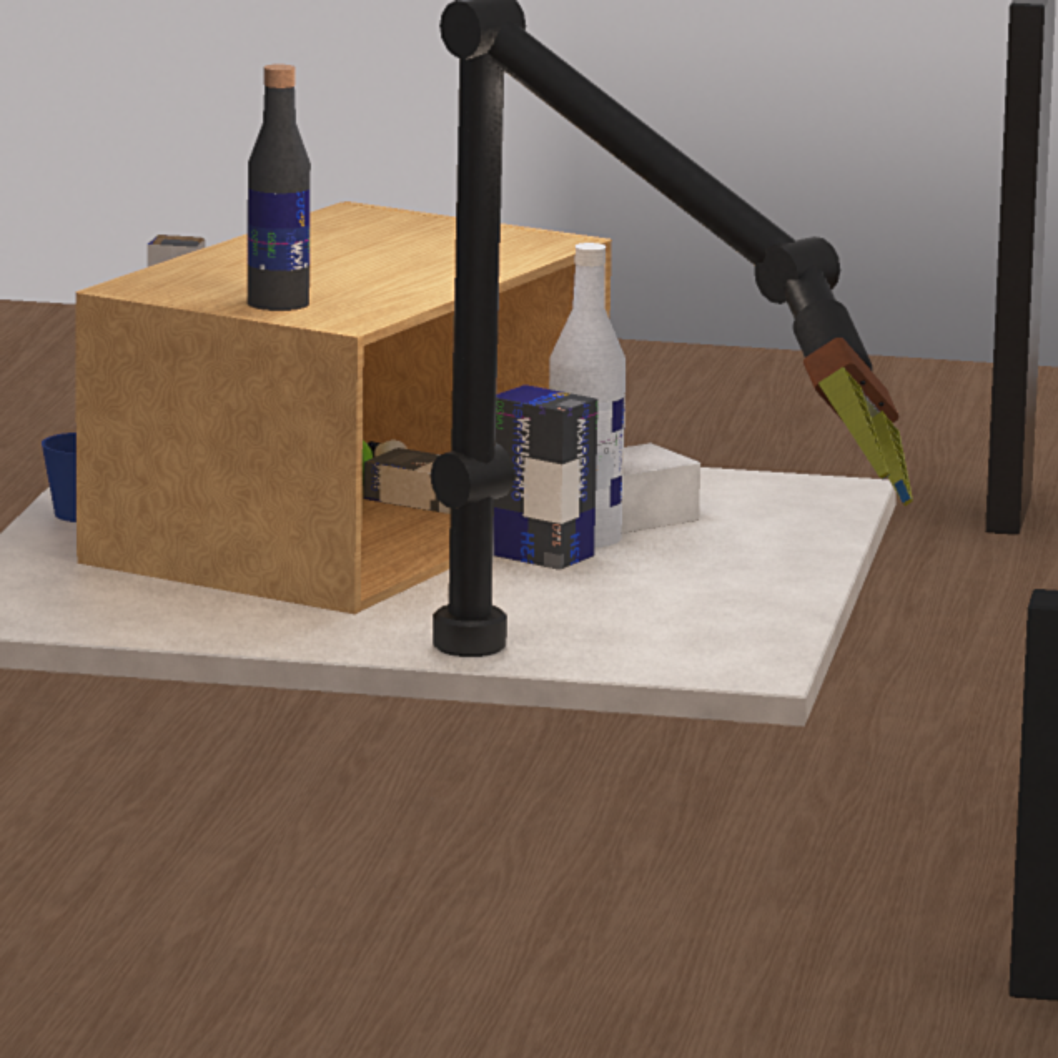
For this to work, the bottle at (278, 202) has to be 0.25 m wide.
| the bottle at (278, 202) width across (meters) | 0.06 |
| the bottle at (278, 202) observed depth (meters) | 4.77 |
